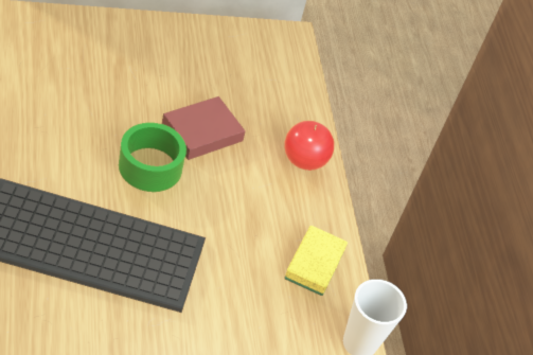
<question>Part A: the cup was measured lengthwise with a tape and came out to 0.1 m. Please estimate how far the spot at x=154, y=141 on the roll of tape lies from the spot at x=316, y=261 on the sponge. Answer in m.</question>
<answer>About 0.3 m.</answer>
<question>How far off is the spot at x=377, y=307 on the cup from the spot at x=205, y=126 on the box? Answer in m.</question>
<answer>About 0.4 m.</answer>
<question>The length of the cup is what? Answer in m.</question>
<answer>0.1 m.</answer>
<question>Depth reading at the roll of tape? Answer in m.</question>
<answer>About 1.4 m.</answer>
